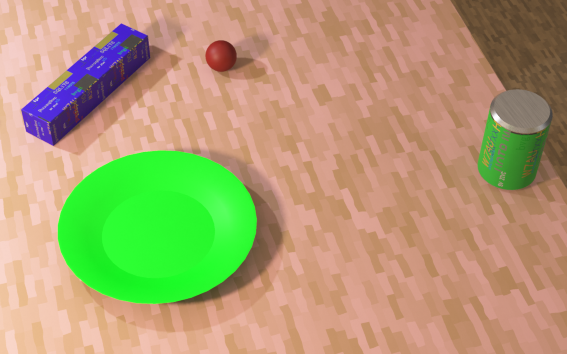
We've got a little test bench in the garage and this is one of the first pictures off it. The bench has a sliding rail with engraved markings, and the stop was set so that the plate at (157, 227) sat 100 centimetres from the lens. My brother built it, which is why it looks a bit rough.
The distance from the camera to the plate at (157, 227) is 100 centimetres.
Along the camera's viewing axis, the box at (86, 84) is 108 centimetres out.
